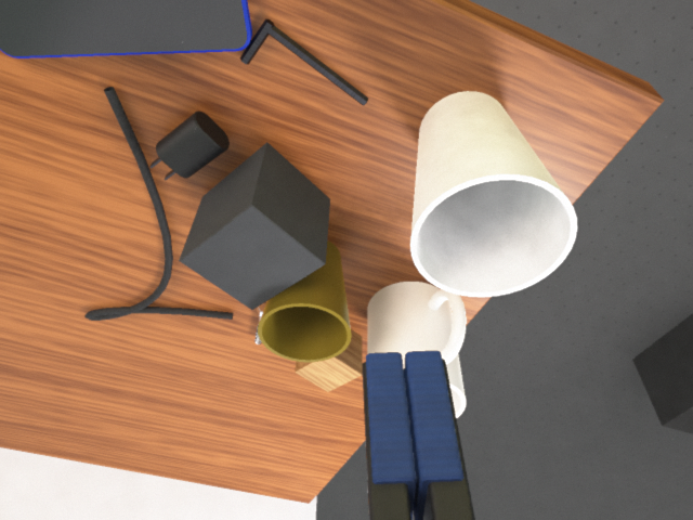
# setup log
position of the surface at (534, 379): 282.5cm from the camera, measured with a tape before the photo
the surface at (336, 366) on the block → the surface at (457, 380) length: 15.7cm
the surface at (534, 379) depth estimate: 282.5cm
